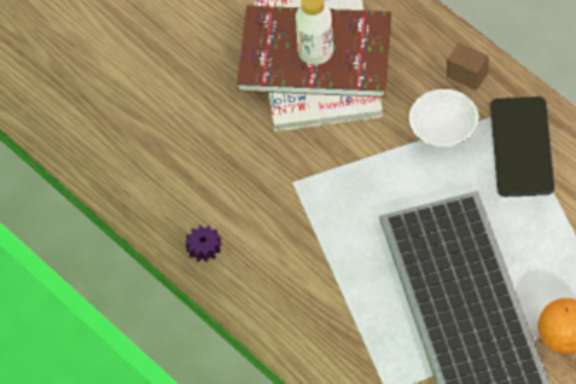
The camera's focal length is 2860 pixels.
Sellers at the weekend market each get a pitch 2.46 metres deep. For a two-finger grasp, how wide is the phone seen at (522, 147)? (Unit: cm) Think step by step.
Distance from the camera ≈ 366.0 cm
Endpoints: (493, 149), (550, 144)
Span in the image = √((550 - 493)² + (149 - 144)²) = 57 px
Actual span = distance from the camera · span in the image / focal length = 366.0 · 57 / 2860 = 7.3 cm
